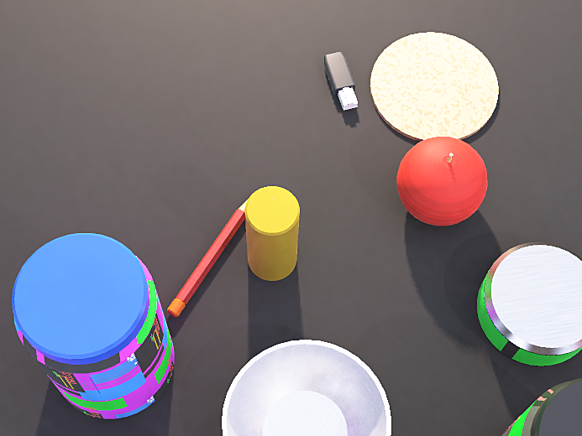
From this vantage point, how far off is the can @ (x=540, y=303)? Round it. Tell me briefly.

Approximately 0.67 meters.

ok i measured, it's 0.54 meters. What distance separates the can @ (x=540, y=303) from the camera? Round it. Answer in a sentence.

It's 0.54 meters away.

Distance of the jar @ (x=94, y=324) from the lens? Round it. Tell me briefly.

0.44 meters.

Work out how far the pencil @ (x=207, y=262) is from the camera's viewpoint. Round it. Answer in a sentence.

The depth is 0.57 meters.

